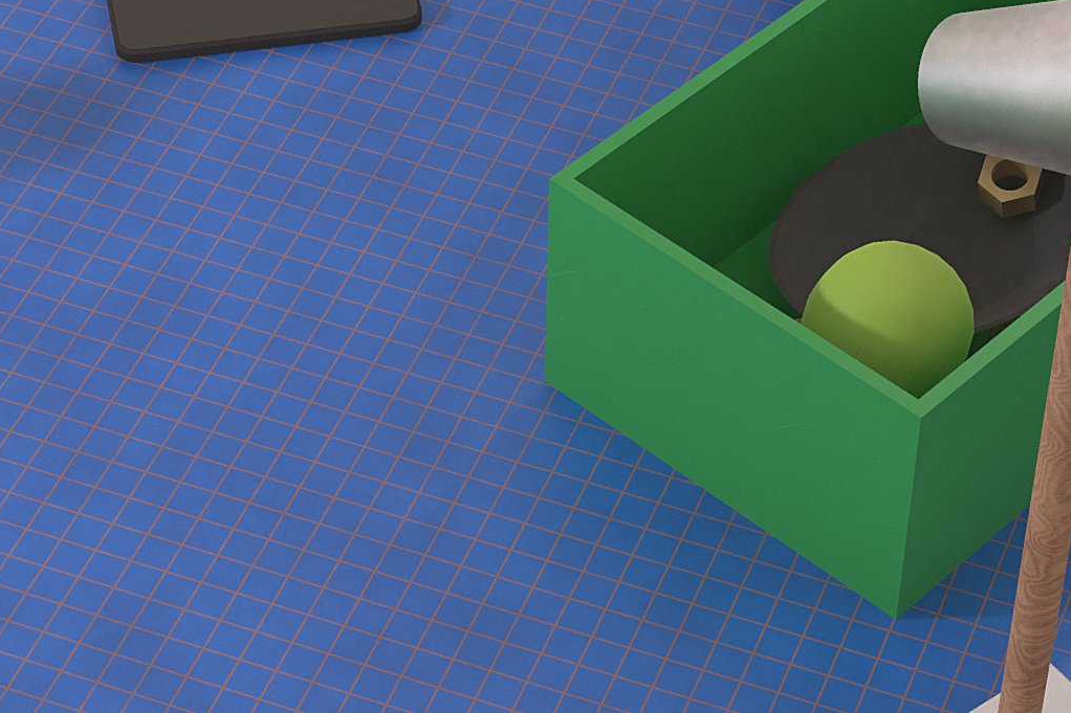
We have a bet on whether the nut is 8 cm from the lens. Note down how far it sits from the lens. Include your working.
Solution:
Physical size ≈ 2.7 cm
Opposite edges: (978, 181), (1038, 196)
Apparent size = sqrt((1038 - 978)^2 + (196 - 181)^2) = 62 px
Focal length ≈ 3660 px
Depth = focal length * physical size / apparent size = 3660 * 2.7 / 62 = 159.4 cm
